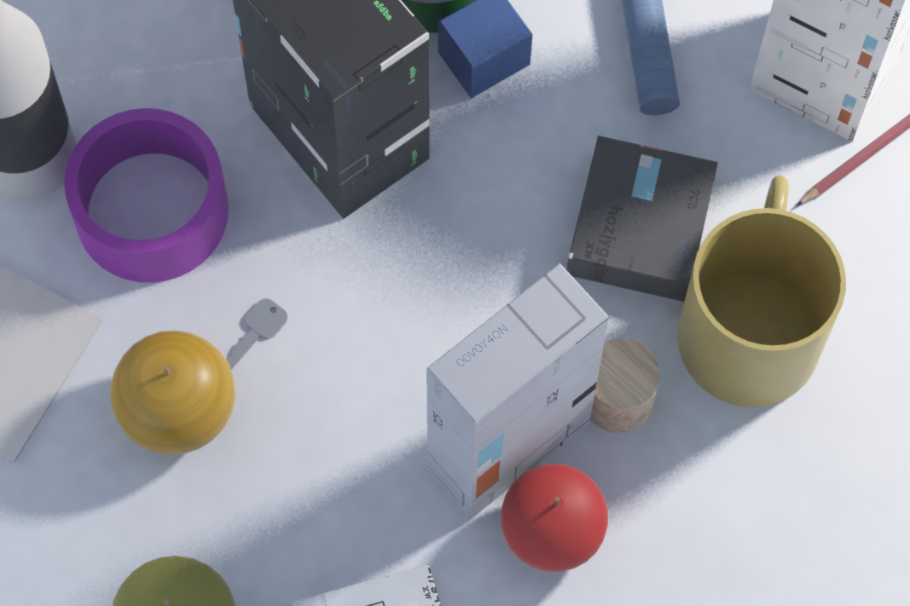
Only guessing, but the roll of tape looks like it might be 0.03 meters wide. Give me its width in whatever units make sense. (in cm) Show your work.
Depth ~ 144.1 cm
Edge pixels: (73, 219), (222, 170)
Span in the image = sqrt((222 - 73)**2 + (219 - 170)**2) = 157 px
Focal length ~ 2490 px
Actual span = depth * span in the image / focal length = 144.1 * 157 / 2490 = 9.1 cm
